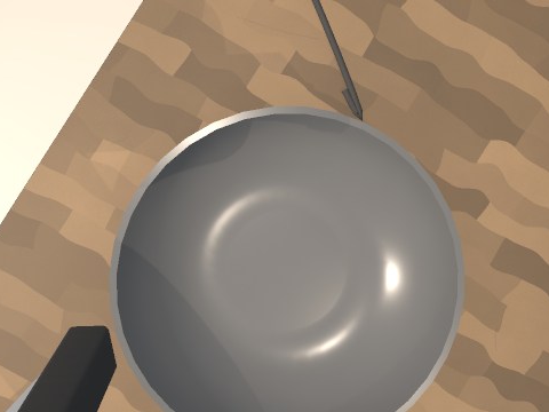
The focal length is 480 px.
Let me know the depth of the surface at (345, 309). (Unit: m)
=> about 0.239 meters
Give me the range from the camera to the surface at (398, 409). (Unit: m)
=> about 0.208 meters
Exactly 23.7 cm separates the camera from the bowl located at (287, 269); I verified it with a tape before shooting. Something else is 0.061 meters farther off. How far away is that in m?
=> 0.298 meters
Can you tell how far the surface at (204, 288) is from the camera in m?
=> about 0.236 meters
